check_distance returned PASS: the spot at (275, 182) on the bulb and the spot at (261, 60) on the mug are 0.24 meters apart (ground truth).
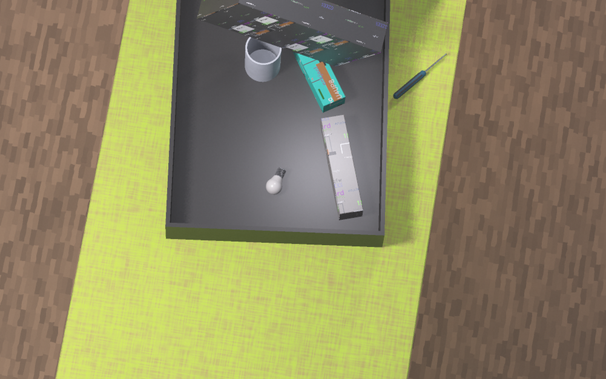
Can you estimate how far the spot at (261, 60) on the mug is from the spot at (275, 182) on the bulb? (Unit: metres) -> 0.24
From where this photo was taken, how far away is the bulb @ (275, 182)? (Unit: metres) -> 5.11
